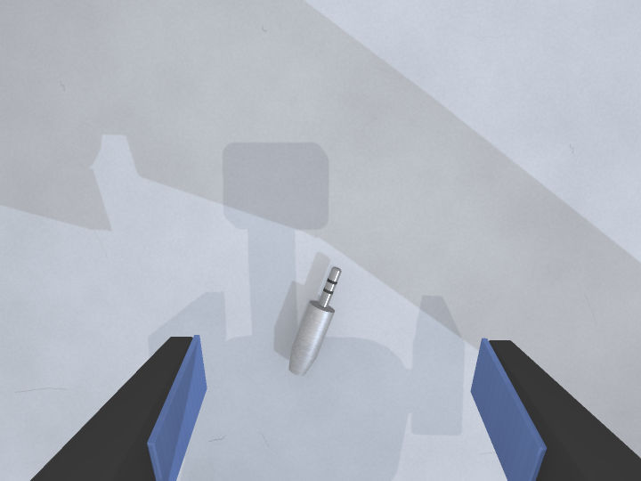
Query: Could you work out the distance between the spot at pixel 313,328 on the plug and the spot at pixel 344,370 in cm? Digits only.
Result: 2.3
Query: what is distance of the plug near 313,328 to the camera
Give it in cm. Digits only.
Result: 13.9
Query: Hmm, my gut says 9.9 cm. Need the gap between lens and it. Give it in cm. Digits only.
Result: 13.9
